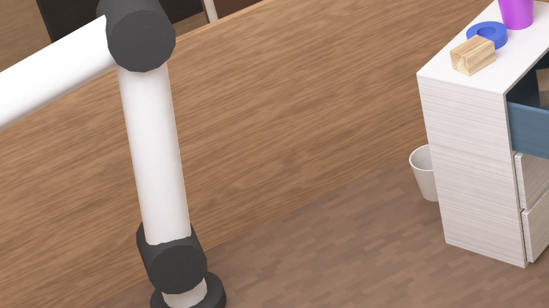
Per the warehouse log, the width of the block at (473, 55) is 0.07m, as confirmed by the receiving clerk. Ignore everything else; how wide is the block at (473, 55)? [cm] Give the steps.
Actual size = 7.0 cm (from the question)
There's nothing to calculate: the width is 7.0 cm.
